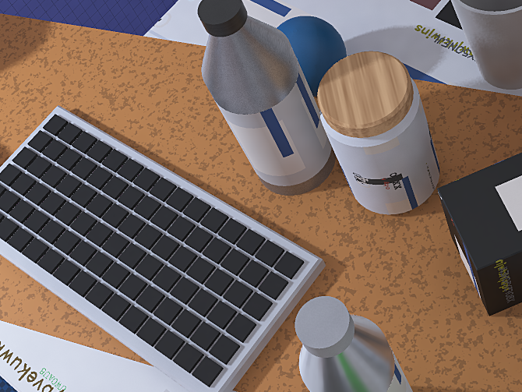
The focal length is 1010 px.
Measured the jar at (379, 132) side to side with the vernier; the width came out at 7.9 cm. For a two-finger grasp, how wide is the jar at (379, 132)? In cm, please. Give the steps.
True span: about 7.9 cm (given)
There's nothing to calculate: the width is 7.9 cm.
